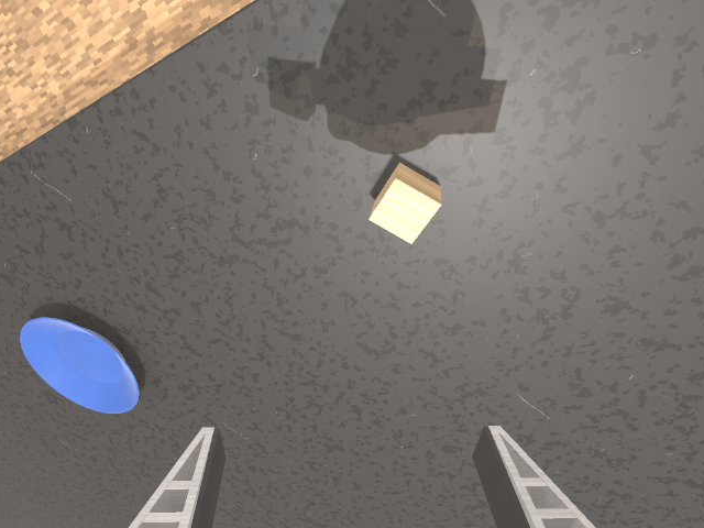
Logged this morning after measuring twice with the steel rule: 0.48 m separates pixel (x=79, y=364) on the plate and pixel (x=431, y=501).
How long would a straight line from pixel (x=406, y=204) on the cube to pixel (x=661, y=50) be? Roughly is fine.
I get 0.16 m.
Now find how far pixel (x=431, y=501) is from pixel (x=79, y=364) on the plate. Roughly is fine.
That's given as 0.48 m.
